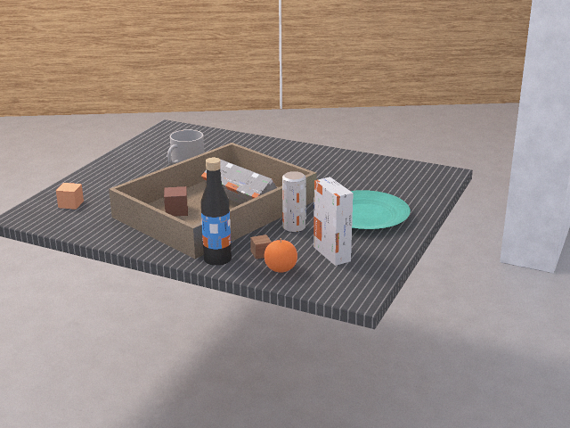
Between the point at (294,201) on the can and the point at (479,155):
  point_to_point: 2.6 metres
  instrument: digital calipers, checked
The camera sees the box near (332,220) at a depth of 2 metres.
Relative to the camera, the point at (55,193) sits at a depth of 2.5 metres.
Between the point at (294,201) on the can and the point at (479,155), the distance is 2.6 metres.
